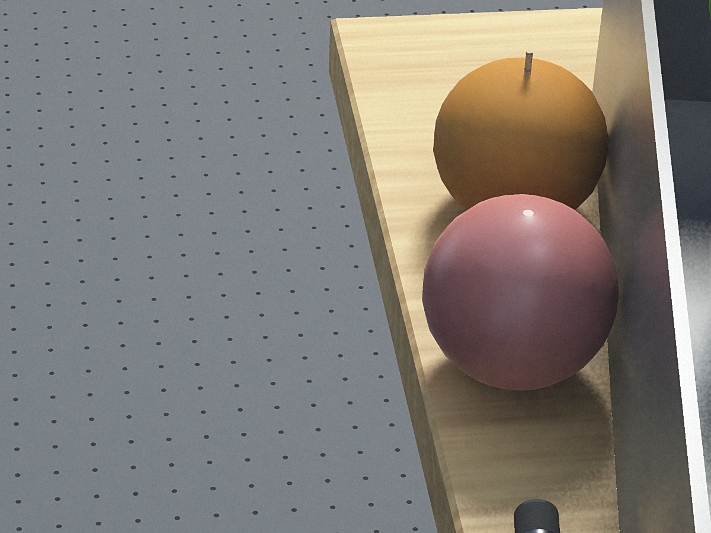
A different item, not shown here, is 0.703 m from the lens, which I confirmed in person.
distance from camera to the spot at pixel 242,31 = 2.258 m
